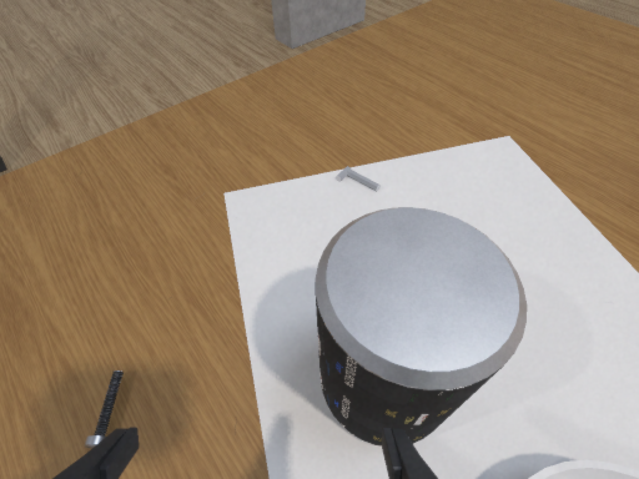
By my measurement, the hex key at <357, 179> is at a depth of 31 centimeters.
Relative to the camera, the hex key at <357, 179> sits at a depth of 31 centimeters.
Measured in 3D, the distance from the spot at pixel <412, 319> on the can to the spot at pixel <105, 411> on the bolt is 18 centimeters.
